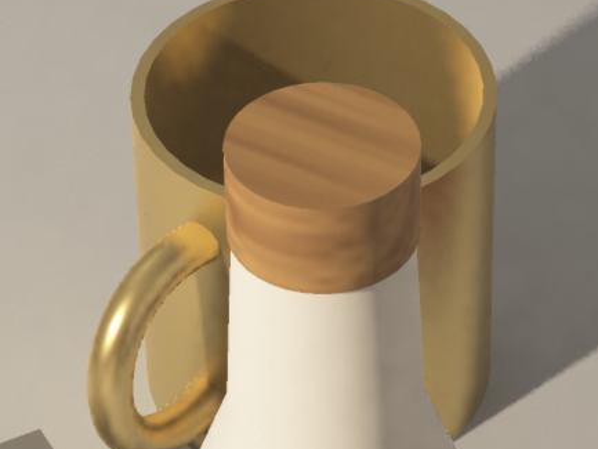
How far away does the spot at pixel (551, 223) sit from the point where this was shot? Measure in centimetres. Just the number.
89.5

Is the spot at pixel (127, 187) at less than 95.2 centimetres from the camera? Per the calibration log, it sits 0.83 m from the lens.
yes

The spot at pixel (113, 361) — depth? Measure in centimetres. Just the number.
71

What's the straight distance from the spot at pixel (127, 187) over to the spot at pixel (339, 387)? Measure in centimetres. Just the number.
31.2

